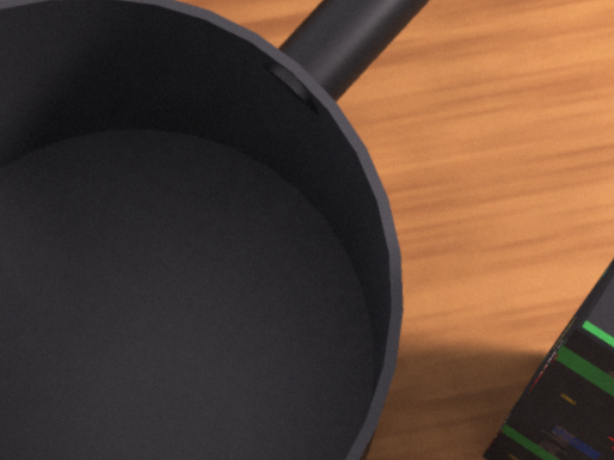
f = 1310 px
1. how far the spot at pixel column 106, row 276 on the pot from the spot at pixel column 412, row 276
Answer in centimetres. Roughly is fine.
10 centimetres
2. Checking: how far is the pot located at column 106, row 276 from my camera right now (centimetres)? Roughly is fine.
43 centimetres
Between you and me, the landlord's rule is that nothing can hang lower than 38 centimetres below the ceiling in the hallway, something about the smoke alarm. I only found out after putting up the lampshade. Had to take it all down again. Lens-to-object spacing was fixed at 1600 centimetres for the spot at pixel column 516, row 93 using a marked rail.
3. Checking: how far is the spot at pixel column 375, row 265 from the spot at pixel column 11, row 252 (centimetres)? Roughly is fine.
13 centimetres
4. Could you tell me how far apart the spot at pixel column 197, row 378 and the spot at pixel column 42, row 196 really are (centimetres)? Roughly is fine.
8 centimetres
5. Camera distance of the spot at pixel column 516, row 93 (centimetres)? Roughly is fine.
It looks closer to 45 centimetres, so I'd double-check that 1600 centimetres.
